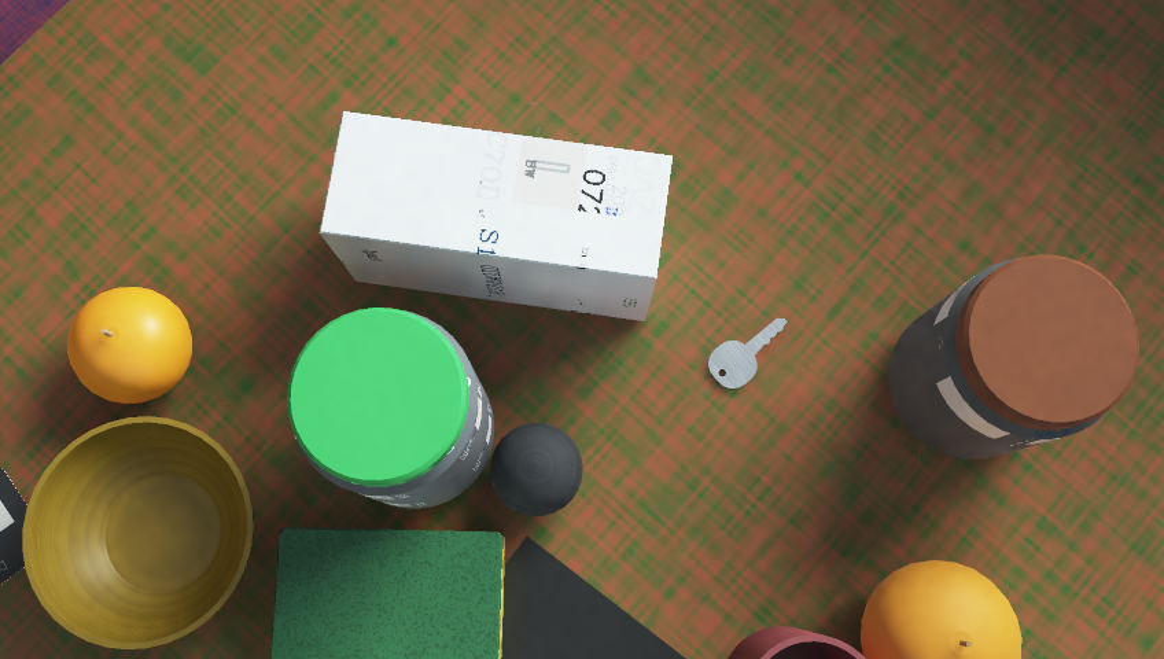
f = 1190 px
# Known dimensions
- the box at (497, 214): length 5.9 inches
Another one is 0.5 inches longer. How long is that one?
That comes to 6.4 inches.
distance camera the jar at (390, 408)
18.7 inches from the camera.
